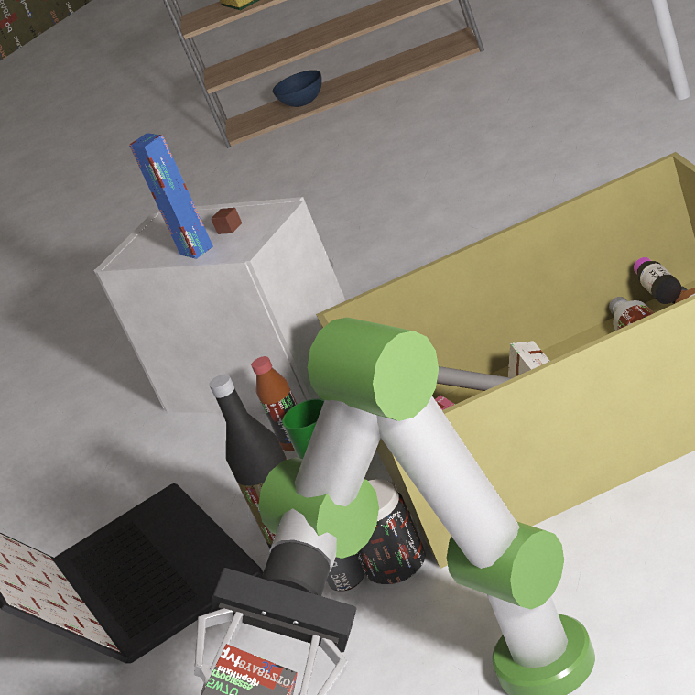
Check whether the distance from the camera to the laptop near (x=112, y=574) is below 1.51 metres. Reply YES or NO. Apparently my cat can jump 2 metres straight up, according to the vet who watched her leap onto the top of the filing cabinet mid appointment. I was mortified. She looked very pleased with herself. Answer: NO.
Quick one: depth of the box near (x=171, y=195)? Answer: 2.35 metres.
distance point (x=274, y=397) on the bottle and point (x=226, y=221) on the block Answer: 0.3 metres.
